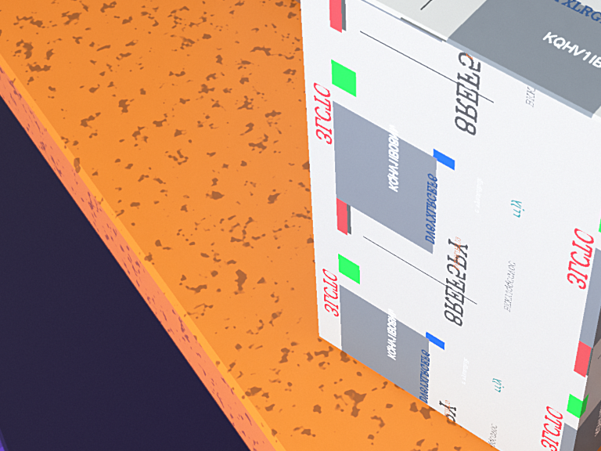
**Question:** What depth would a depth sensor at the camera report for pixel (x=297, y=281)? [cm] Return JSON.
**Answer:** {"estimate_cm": 50.9}

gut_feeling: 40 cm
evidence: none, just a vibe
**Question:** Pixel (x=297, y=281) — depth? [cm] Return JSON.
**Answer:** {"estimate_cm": 50.9}

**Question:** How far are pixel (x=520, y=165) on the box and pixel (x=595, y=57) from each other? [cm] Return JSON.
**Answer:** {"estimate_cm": 3.3}

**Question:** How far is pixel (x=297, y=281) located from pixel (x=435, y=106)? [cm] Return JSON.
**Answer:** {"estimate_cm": 14.7}

